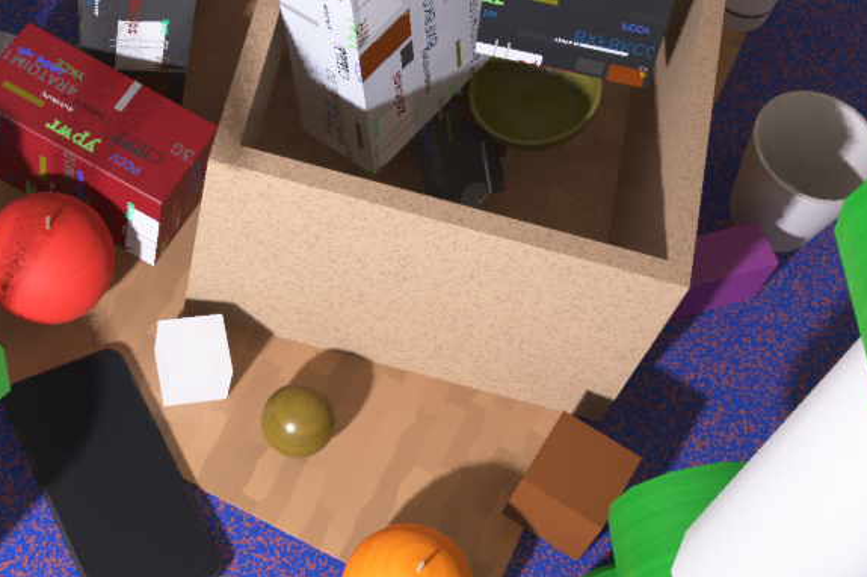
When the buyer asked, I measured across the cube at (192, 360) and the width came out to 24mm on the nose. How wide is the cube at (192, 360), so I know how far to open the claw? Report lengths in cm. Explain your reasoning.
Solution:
Real span = 2.4 cm (given)
Answer: 2.4 cm
